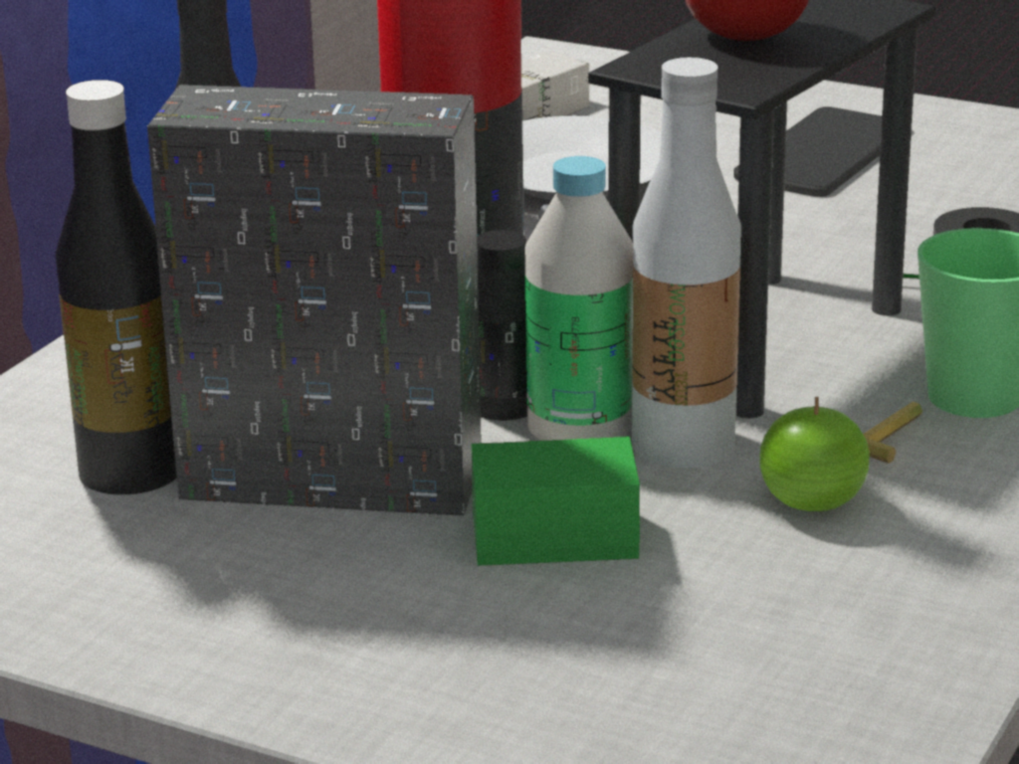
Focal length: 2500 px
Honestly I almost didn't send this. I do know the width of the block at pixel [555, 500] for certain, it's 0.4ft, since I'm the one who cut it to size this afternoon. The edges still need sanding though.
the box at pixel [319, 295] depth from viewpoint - 6.1ft
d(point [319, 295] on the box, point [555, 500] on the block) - 0.8ft
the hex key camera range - 6.6ft
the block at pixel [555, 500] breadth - 0.4ft
